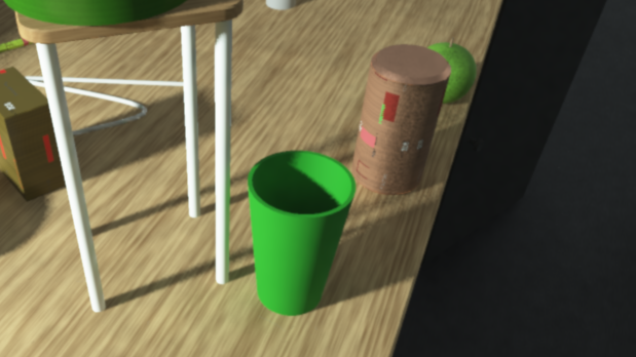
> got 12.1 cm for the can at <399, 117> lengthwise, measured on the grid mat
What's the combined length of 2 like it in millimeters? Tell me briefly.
It works out to 242 mm.
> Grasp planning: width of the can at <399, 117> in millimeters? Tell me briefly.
58 mm wide.
